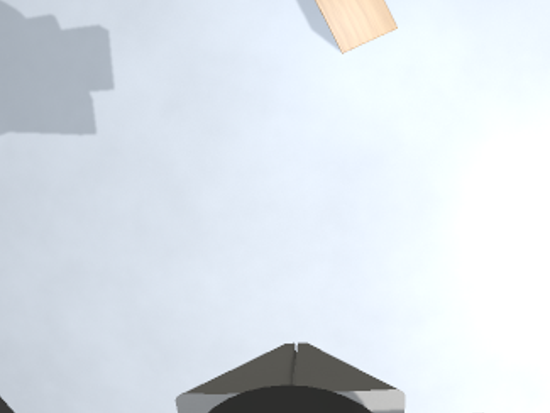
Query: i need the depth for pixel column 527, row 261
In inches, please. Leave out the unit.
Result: 12.5
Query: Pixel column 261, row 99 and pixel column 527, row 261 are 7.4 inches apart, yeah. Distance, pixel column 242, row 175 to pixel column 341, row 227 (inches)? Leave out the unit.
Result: 2.6
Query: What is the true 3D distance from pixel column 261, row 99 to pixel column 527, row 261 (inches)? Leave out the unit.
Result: 7.4
